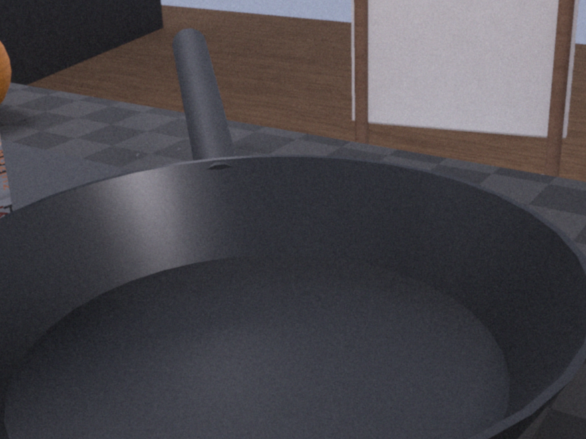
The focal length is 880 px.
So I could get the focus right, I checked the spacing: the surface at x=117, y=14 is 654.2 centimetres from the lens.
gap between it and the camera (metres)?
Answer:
6.542 m
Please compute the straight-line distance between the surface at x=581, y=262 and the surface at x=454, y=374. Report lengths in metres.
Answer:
about 0.081 m
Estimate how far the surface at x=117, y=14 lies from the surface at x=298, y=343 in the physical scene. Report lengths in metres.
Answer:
about 6.422 m
